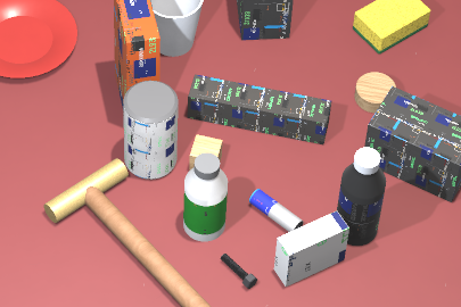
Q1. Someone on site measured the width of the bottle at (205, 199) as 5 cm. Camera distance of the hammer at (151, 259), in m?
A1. Roughly 2.05 m

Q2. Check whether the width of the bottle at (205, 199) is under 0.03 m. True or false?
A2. False

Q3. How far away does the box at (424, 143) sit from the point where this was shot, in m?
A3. Roughly 2.1 m

